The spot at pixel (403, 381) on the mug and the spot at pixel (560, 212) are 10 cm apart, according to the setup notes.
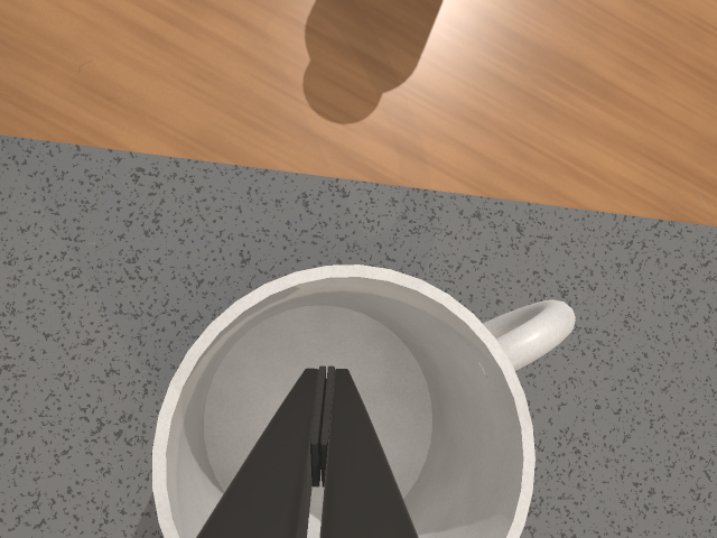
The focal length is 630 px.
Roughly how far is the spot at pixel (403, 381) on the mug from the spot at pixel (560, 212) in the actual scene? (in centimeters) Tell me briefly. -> From what you told me, 10 cm.
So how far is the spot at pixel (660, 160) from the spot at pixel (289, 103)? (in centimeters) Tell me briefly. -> Straight line: 16.6 cm.
